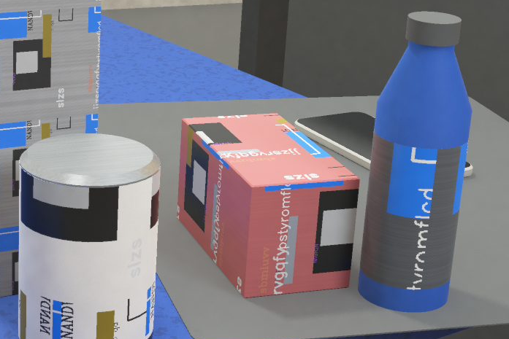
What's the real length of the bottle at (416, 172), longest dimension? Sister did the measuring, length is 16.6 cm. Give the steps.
Physical size ≈ 16.6 cm (your figure)
No estimate is needed, so the answer is 16.6 cm.
